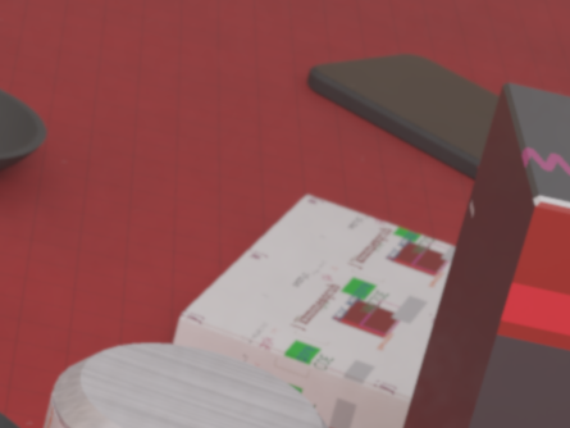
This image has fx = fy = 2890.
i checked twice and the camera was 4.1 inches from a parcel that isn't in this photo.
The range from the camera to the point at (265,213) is 38.8 inches.
